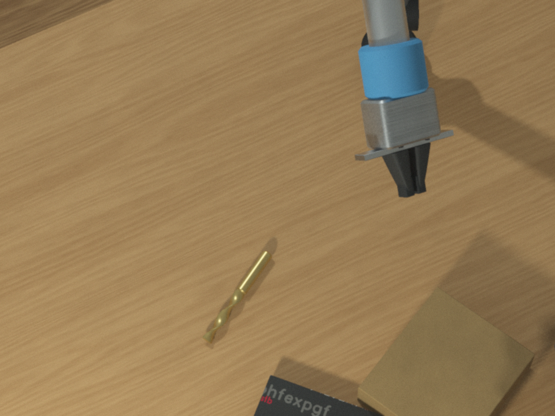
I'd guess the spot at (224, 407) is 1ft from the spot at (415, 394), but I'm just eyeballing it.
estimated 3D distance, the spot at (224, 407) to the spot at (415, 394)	0.7ft.
